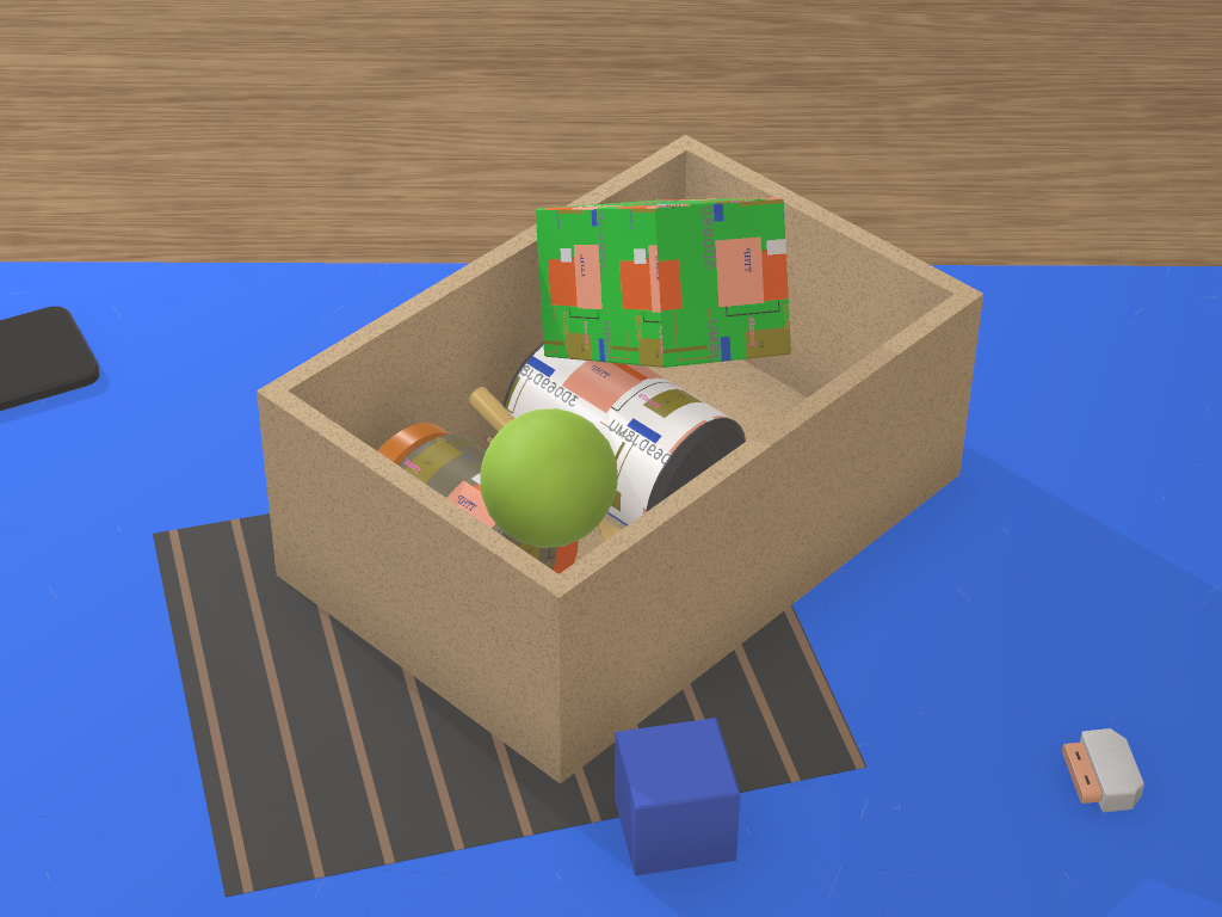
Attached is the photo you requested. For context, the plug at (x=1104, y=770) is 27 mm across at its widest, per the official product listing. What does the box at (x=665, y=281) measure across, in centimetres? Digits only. 6.7
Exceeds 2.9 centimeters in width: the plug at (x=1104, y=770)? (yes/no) no
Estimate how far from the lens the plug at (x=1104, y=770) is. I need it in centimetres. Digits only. 102.1
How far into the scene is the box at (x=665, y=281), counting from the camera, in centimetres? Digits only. 103.5
